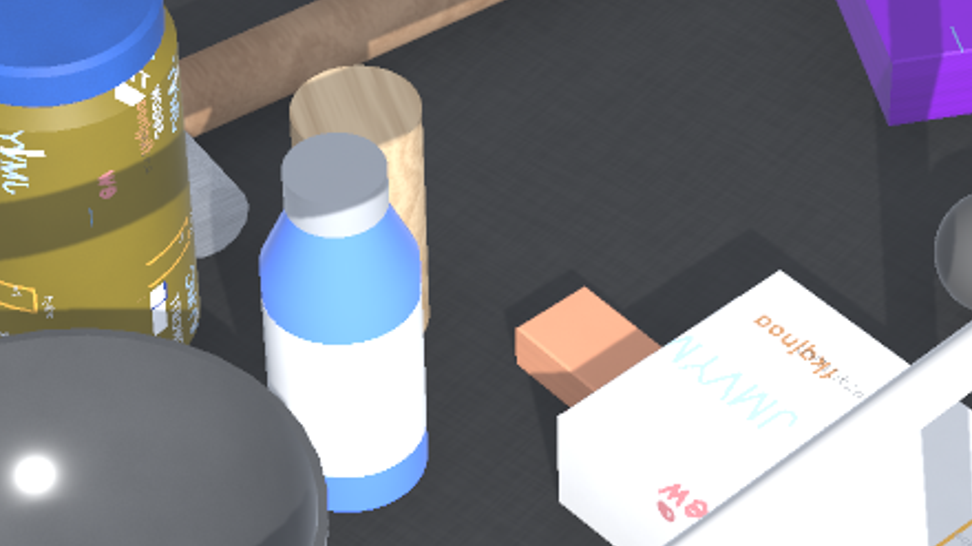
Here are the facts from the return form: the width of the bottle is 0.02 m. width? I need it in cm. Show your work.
Physical size ≈ 2.0 cm (given)
No estimate is needed, so the answer is 2.0 cm.
